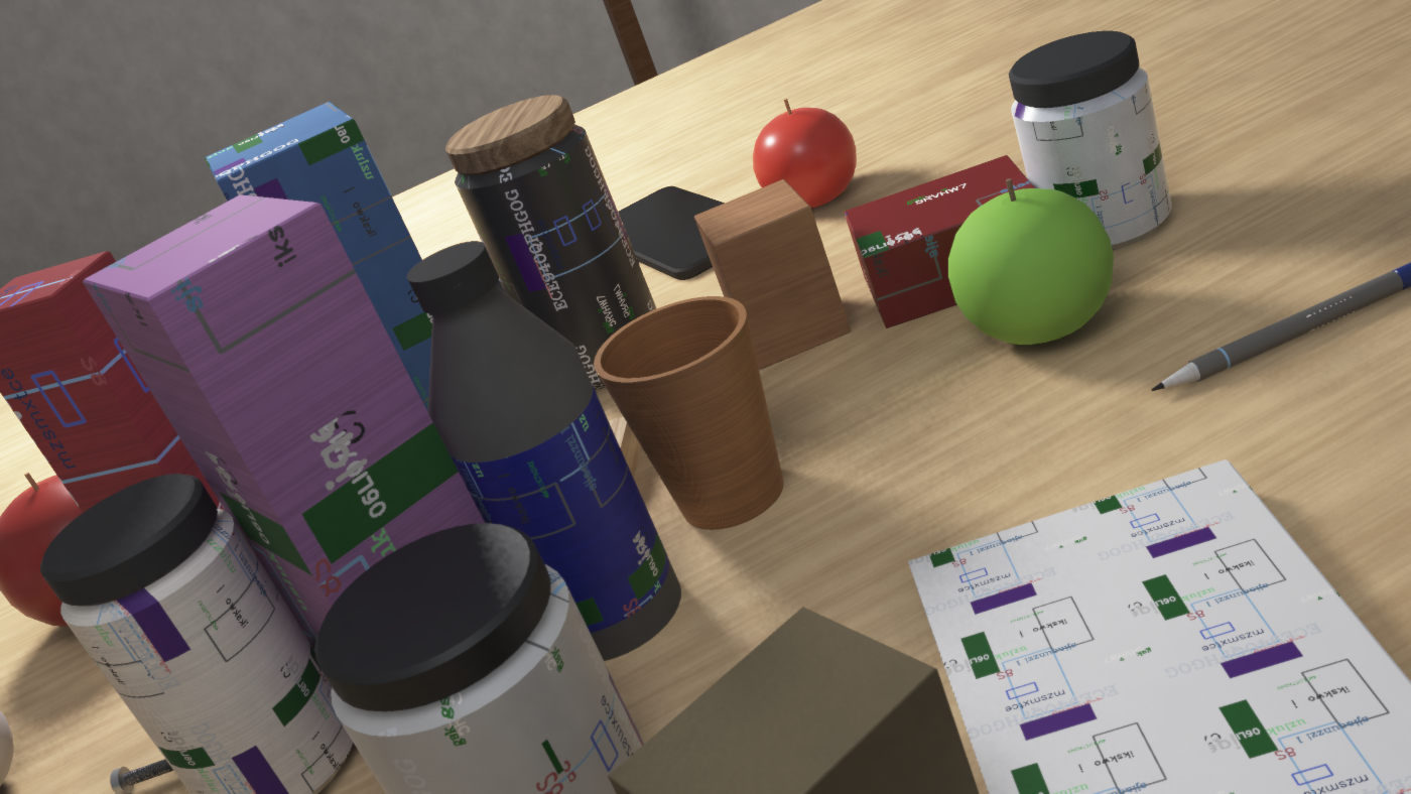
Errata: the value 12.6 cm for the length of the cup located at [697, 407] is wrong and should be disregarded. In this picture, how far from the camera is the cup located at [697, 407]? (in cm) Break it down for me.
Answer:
True size: about 10.1 cm
Edge pixels: (662, 307), (717, 529)
Size in the image = sqrt((717 - 662)^2 + (529 - 307)^2) = 229 px
Focal length: about 1320 px
Depth = focal length * true size / size in the image = 1320 * 10.1 / 229 = 58.2 cm
